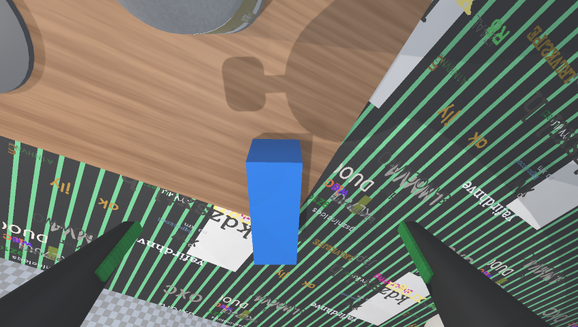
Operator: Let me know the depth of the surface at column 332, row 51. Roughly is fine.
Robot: 17 centimetres.
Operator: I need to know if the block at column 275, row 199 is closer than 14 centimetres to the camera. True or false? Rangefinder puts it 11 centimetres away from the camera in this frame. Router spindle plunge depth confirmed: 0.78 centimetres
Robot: True.
